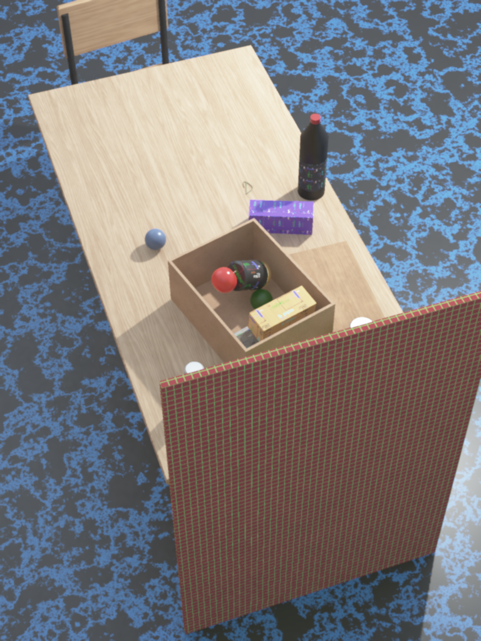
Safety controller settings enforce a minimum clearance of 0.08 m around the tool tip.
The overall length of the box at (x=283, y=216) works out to 0.2 m.
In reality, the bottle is 0.09 m wide.
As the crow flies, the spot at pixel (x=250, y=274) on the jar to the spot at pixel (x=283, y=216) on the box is 0.32 m.
